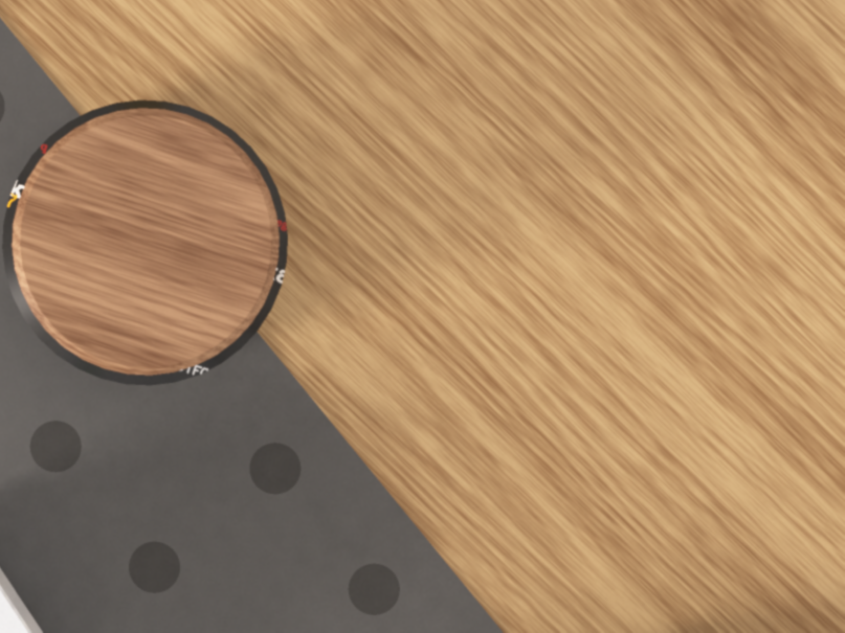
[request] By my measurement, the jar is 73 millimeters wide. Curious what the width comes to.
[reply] 73 millimeters
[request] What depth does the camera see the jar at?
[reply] 1141 millimeters
